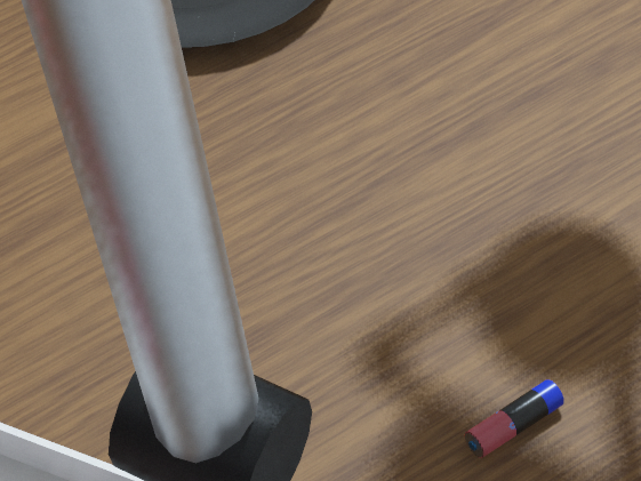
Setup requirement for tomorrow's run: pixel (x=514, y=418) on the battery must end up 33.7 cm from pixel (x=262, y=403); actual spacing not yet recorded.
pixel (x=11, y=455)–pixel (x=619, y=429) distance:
28.8 cm
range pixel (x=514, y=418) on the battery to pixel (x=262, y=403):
23.1 cm
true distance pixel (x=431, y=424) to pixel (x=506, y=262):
10.6 cm
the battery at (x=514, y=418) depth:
119.7 cm
